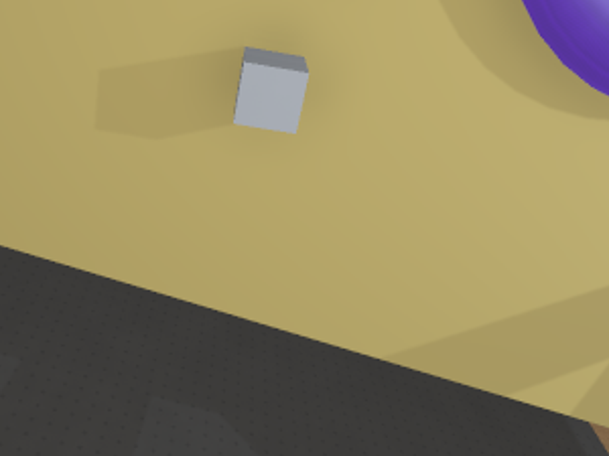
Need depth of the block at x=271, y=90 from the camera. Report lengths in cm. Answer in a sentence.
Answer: The camera depth at the block at x=271, y=90 is 31.4 centimeters.
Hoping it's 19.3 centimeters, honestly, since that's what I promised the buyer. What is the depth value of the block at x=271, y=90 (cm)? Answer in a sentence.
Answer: The camera is separated from the block at x=271, y=90 by 31.4 centimeters.
